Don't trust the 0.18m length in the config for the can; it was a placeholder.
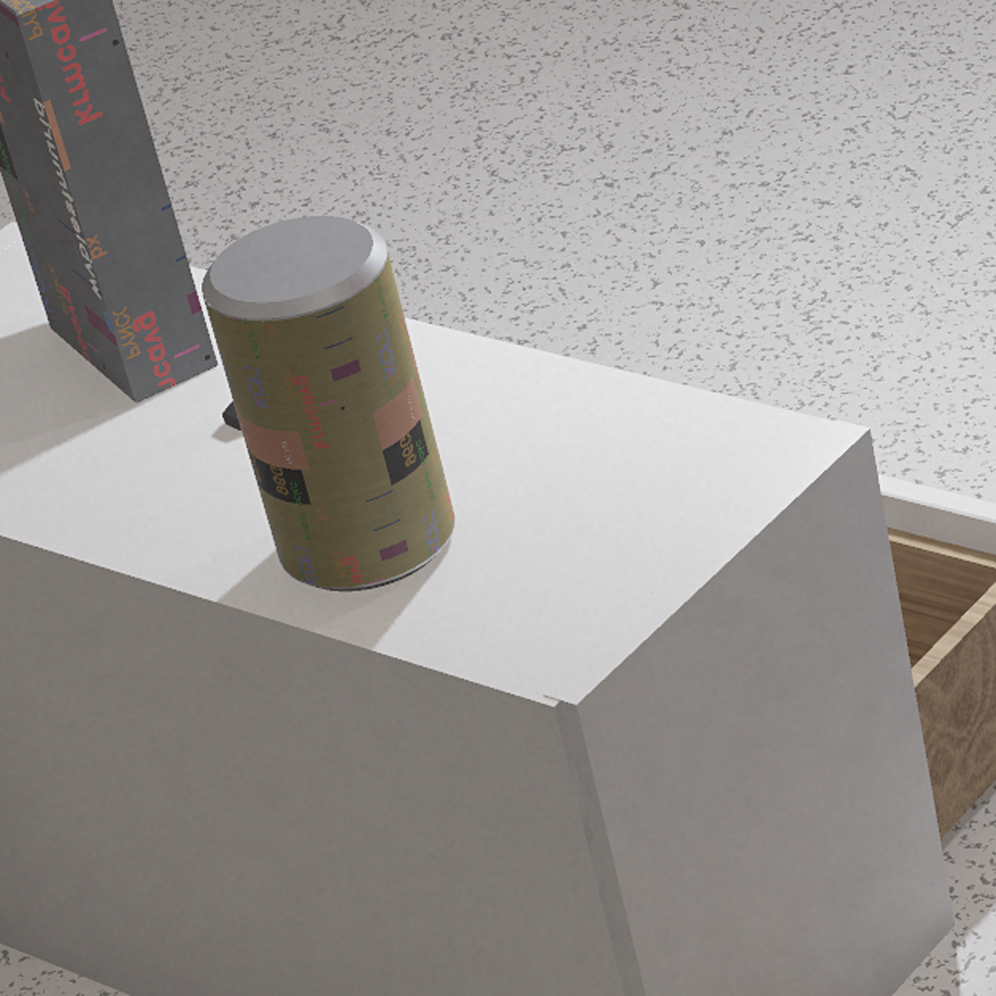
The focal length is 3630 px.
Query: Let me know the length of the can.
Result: The span of the can along its longest direction is 0.13m.
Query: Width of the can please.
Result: The width of the can is 0.06m.
